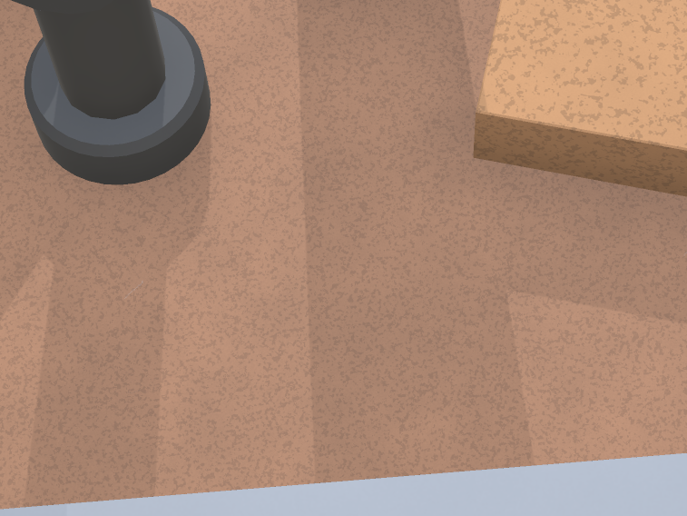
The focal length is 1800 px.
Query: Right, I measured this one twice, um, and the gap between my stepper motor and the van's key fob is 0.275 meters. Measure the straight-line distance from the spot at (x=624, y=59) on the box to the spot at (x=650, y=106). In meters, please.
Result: 0.027
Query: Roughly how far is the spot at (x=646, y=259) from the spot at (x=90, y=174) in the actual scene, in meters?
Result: 0.257
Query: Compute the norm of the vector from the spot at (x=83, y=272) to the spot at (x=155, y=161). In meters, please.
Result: 0.06
